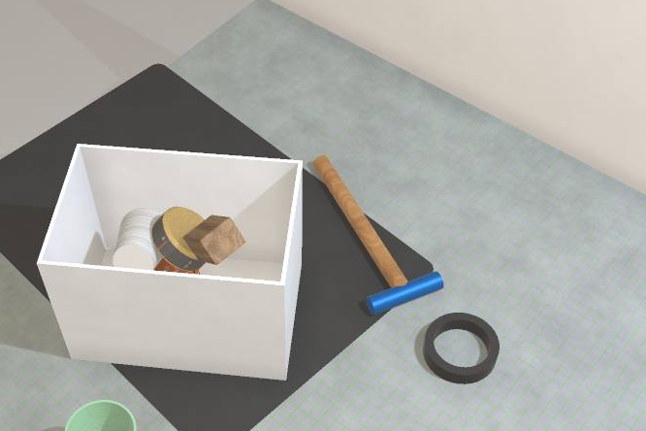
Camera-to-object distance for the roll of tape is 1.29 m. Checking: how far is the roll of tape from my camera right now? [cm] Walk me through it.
Distance = 129.0 cm (as stated)
No estimate is needed, so the answer is 129.0 cm.
